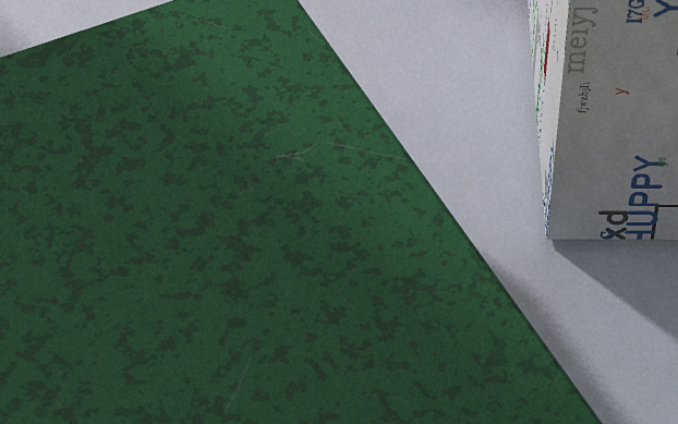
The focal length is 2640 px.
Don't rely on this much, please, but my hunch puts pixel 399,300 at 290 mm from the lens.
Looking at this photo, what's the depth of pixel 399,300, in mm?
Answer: 329
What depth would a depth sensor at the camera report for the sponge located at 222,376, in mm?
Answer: 321
